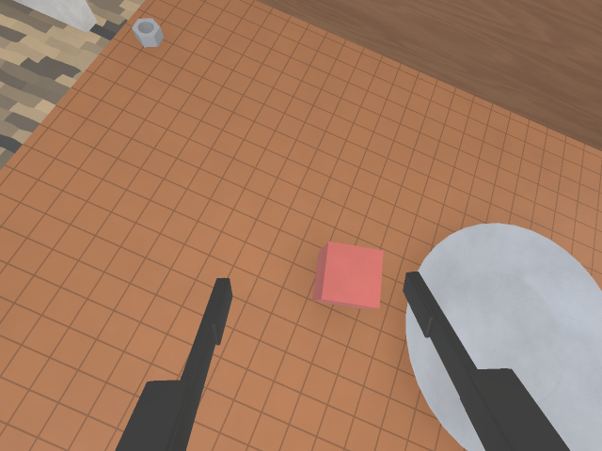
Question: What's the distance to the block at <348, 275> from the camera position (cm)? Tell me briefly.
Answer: Its depth is about 23.8 cm.

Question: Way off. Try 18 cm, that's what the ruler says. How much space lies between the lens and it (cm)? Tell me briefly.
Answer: It's 18 cm away.

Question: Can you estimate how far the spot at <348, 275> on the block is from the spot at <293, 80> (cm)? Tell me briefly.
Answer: I get 18.2 cm.

